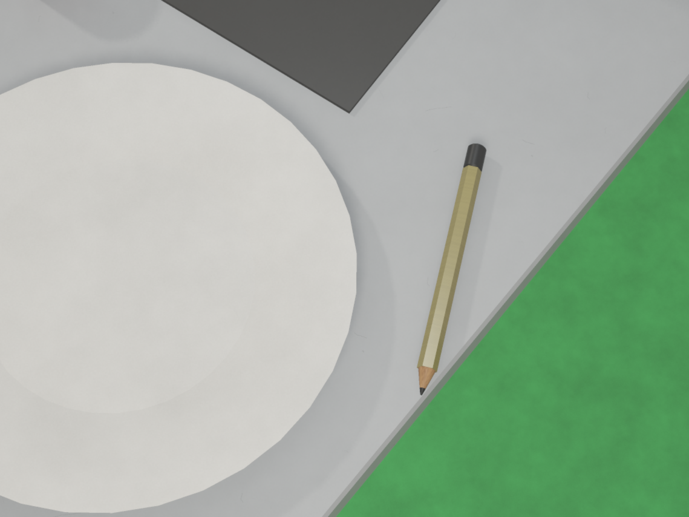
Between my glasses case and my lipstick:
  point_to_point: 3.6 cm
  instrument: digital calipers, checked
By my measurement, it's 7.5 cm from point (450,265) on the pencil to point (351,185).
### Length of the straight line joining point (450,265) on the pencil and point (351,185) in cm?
7.5 cm

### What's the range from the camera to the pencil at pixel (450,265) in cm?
64.4 cm

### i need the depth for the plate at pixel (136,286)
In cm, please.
64.3 cm

